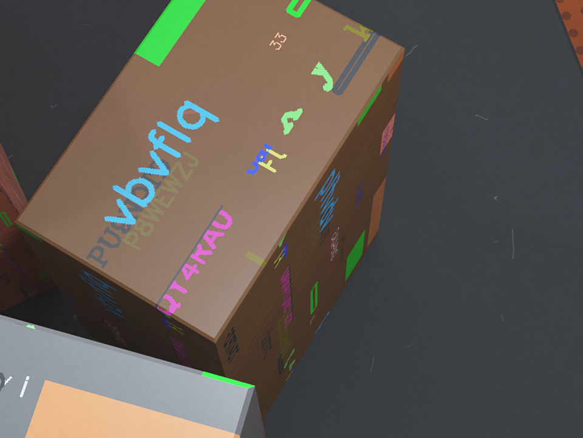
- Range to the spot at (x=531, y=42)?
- 530 mm
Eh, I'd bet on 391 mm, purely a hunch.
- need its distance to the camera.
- 530 mm
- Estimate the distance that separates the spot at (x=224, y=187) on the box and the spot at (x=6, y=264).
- 145 mm
